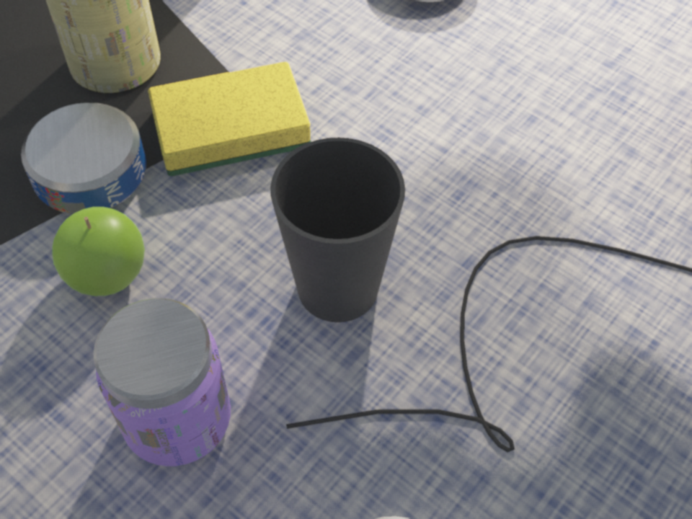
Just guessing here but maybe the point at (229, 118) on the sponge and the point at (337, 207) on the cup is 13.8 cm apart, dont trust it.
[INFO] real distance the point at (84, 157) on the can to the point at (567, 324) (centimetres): 35.9
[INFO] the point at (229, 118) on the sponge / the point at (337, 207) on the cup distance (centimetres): 13.4
